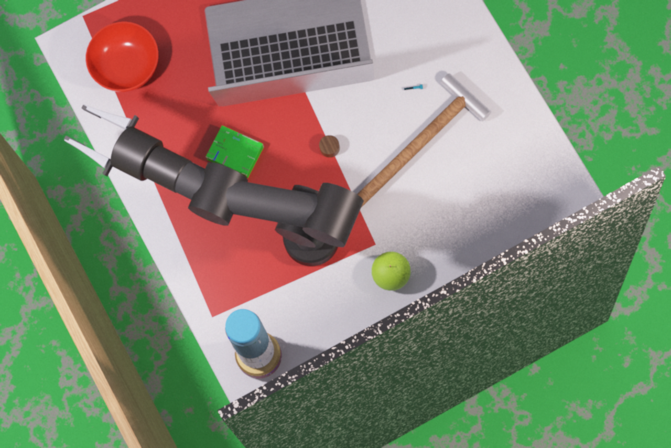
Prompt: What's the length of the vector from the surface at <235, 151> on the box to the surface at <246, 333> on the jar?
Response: 50 centimeters

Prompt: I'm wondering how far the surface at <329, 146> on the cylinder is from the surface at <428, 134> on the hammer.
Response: 19 centimeters

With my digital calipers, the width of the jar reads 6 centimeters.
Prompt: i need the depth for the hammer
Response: 334 centimeters

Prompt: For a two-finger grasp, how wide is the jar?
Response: 6 centimeters

